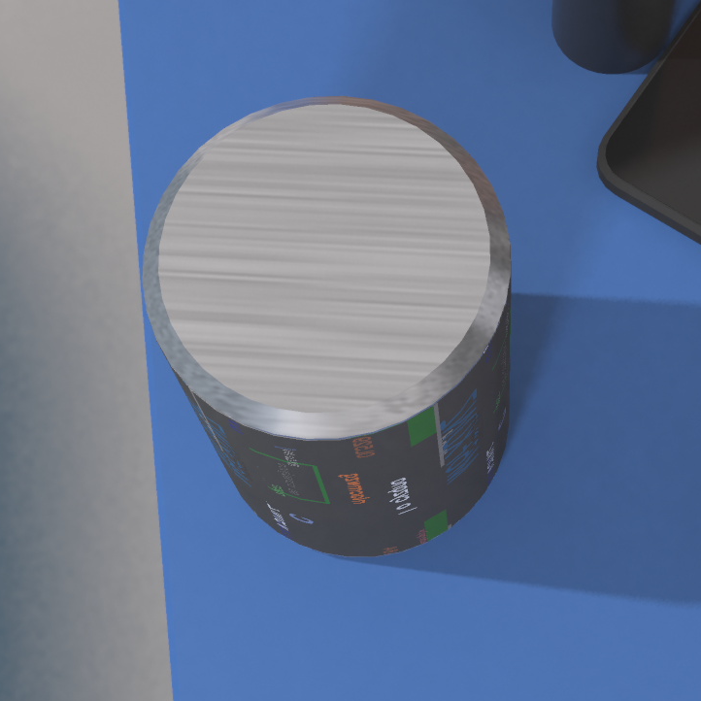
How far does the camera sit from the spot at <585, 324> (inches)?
Approx. 18 inches
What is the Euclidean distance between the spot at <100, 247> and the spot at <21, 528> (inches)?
Approx. 7.5 inches
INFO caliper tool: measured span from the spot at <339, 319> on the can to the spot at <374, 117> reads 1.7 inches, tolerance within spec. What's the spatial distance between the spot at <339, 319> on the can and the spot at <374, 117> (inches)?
1.7 inches
